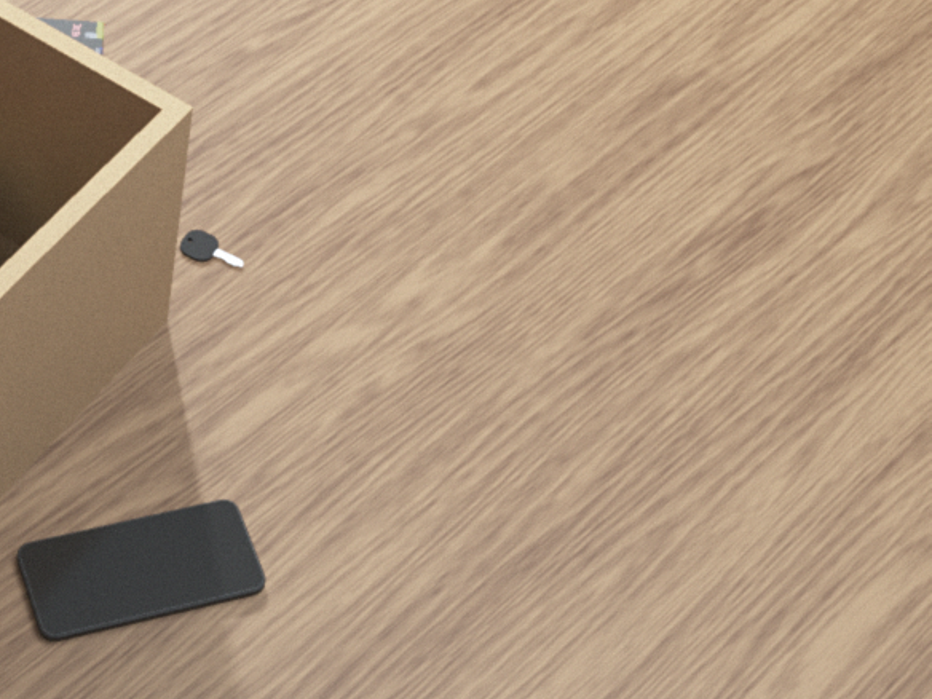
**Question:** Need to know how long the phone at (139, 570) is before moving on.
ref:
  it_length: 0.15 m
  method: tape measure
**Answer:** 0.15 m

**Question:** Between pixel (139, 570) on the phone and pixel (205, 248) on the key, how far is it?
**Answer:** roughly 0.28 m

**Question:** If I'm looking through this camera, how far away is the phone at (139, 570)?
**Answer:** roughly 1.49 m

